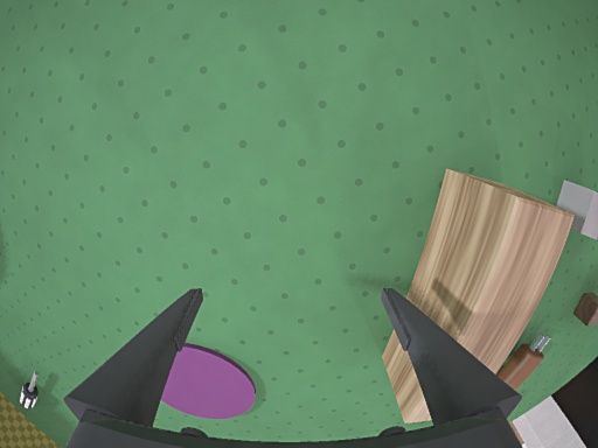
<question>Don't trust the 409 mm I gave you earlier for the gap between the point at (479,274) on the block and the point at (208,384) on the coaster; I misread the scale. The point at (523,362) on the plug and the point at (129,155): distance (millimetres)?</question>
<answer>315 mm or so.</answer>
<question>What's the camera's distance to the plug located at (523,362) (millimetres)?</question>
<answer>About 170 mm.</answer>
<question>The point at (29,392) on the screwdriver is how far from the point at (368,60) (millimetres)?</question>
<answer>Around 443 mm, point to point.</answer>
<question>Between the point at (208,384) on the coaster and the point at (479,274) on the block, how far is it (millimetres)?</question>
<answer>About 182 mm, straight-line.</answer>
